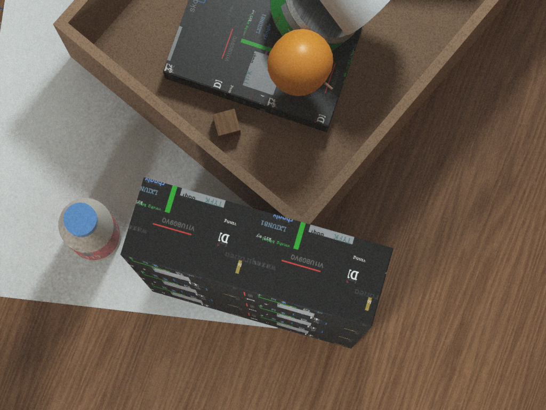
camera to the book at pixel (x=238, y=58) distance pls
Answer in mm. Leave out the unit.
1439
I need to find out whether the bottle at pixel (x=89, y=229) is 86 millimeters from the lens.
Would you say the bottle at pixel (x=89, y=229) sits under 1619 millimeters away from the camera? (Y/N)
Y
